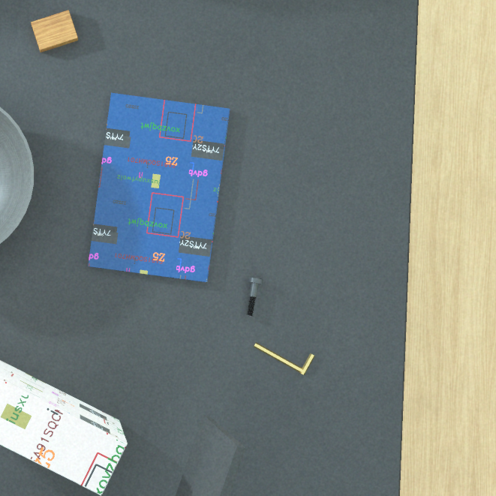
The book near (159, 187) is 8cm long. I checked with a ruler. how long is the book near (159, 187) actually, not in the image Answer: You said it's 8cm.
